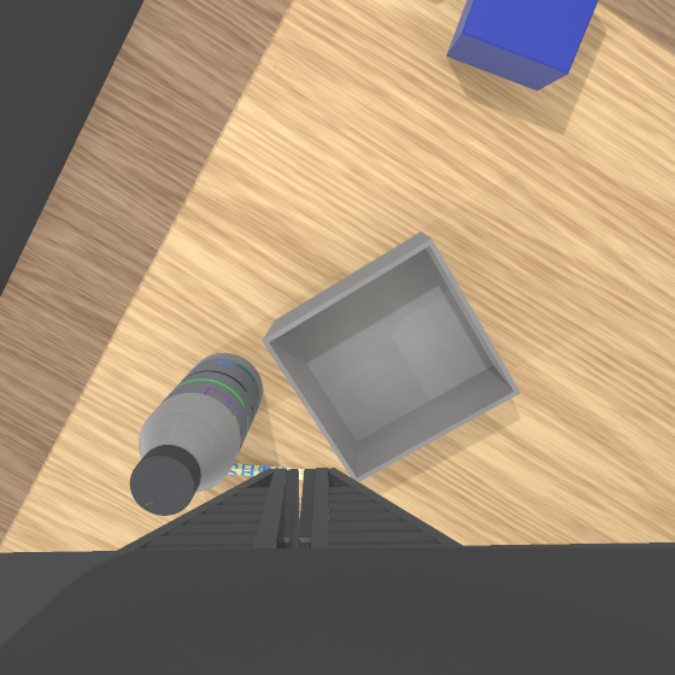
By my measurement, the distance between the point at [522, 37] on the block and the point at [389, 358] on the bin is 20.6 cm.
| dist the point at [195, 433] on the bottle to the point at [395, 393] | 16.1 cm |
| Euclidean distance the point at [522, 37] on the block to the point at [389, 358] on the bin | 20.6 cm |
